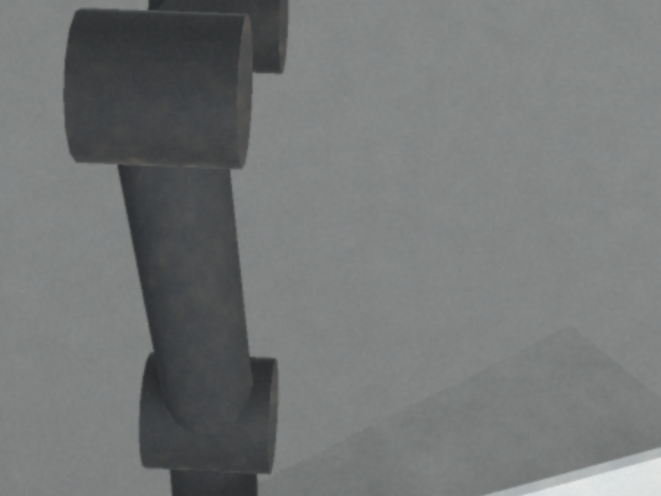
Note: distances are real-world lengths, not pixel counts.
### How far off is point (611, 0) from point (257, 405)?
The distance is about 2.706 metres.

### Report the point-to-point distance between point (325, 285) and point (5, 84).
Roughly 0.871 metres in a straight line.

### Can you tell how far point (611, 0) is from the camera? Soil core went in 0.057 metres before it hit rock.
I'd estimate 3.622 metres.

